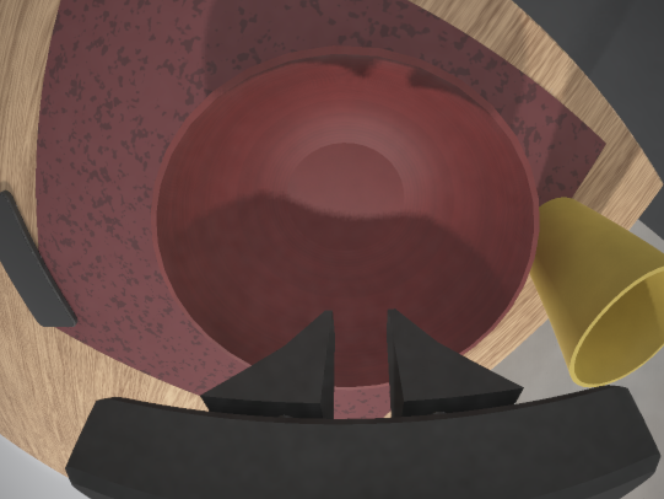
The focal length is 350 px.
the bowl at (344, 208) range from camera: 22.3 cm
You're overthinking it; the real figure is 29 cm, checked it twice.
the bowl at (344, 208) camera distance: 29 cm
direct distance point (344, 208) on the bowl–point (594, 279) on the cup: 20 cm
